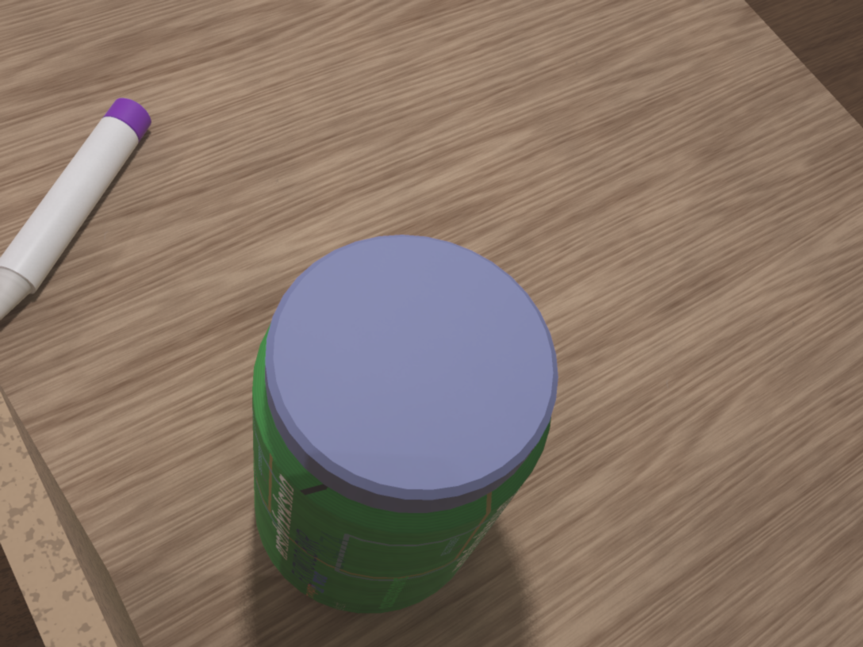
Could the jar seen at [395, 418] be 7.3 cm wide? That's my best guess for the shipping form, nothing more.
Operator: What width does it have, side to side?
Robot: Approx. 7.9 cm.
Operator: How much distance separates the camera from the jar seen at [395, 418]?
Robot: Approx. 23.9 cm.
